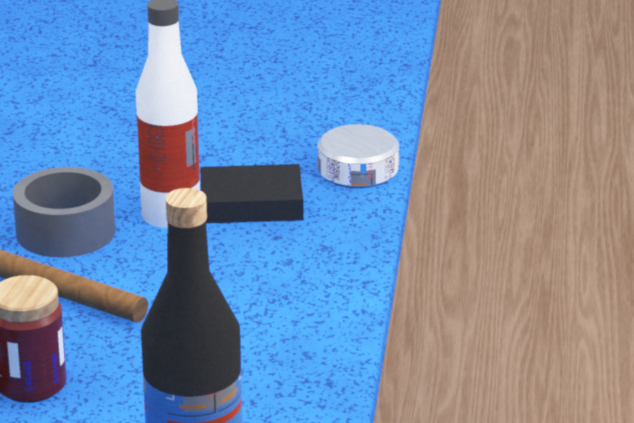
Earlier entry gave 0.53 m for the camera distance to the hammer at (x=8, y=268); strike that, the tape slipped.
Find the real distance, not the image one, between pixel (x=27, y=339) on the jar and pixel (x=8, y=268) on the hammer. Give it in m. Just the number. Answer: 0.22
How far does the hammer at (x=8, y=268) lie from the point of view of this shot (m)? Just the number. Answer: 2.05
